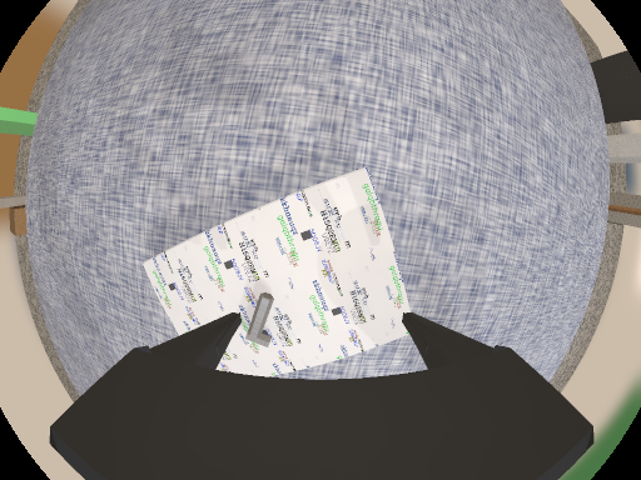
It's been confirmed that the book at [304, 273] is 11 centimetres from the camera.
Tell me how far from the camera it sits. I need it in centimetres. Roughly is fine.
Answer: 11 centimetres.
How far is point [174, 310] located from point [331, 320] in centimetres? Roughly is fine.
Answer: 10 centimetres.
